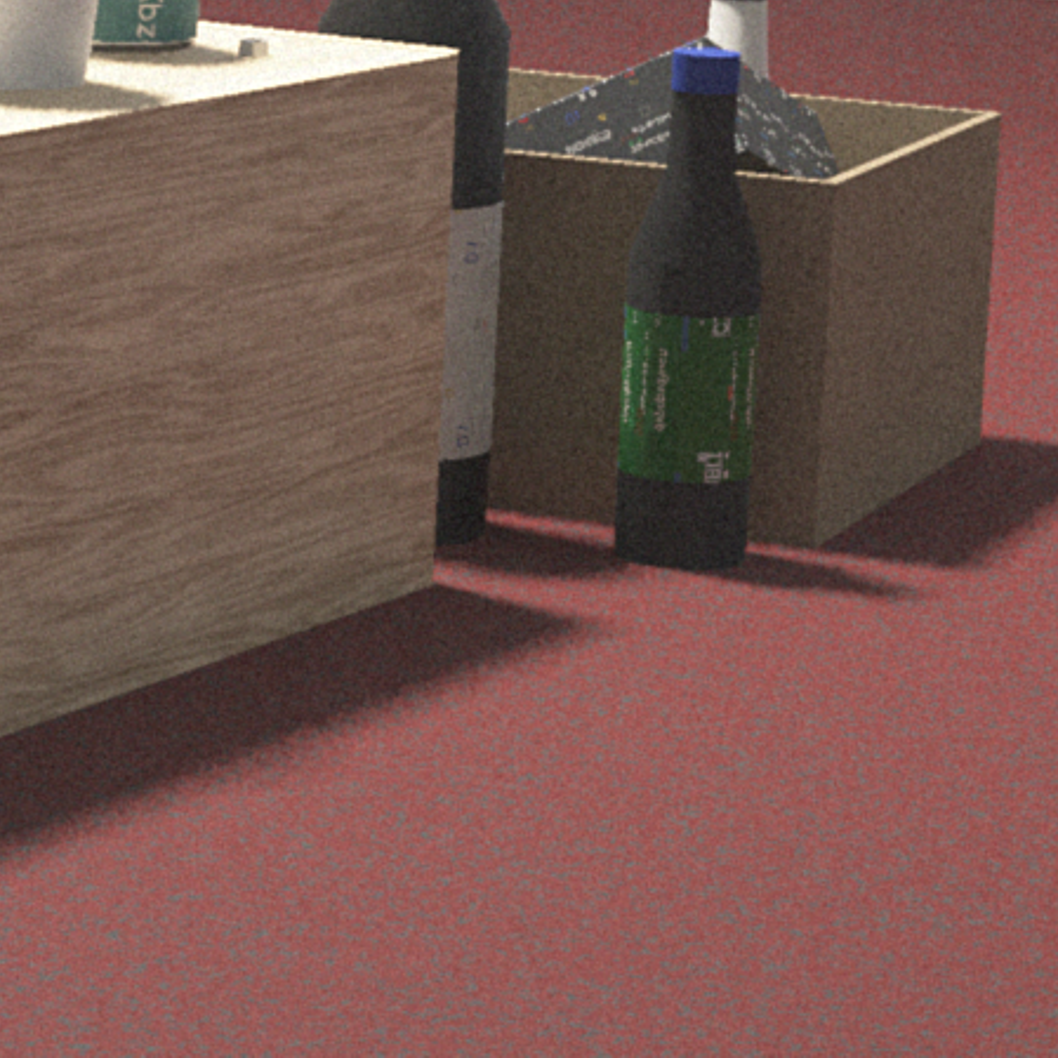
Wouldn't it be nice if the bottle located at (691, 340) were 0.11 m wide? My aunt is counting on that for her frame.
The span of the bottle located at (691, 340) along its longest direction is 0.23 m.
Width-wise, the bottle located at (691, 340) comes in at 0.06 m.
